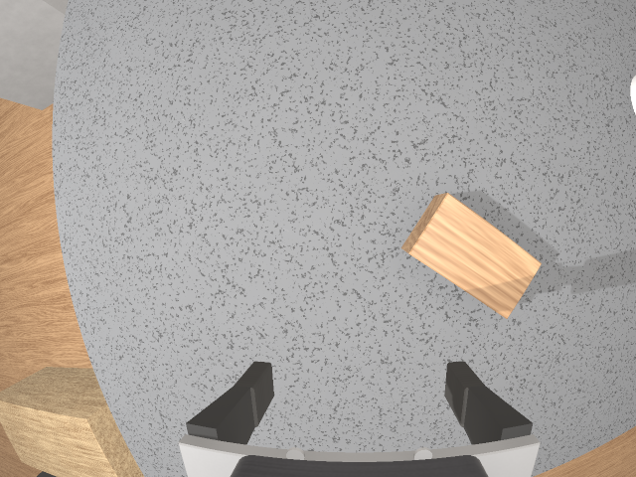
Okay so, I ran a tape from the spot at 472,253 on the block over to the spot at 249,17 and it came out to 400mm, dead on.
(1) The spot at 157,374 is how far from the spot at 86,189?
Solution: approx. 286mm
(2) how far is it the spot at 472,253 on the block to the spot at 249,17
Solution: 400mm
